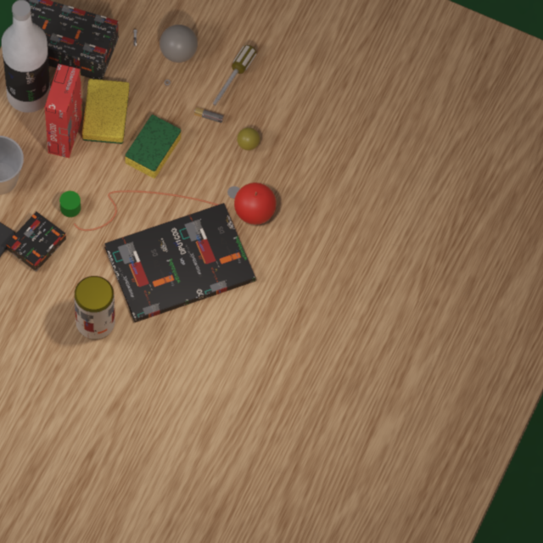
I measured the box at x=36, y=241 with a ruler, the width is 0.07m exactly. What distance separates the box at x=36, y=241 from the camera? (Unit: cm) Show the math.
Actual size ≈ 7.0 cm, as given
Edge pixels: (19, 259), (52, 223)
Size in the image = √((52 - 19)² + (259 - 223)²) = 49 px
Focal length ≈ 2840 px
Distance from the camera = focal length × actual size / size in the image = 2840 × 7.0 / 49 = 405.7 cm
